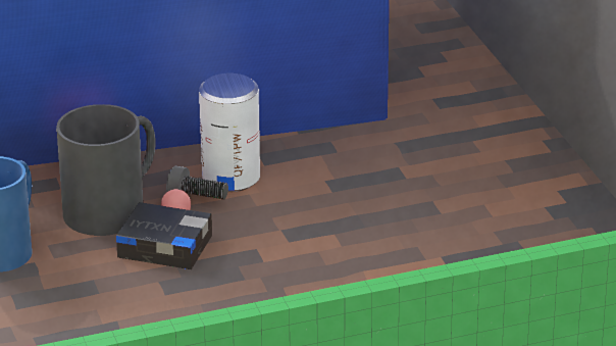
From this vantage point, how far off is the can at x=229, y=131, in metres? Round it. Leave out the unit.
2.5

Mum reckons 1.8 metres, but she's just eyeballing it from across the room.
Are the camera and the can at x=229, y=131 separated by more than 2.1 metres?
Yes.

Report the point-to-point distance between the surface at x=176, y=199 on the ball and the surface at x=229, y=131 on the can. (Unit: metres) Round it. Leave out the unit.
0.1

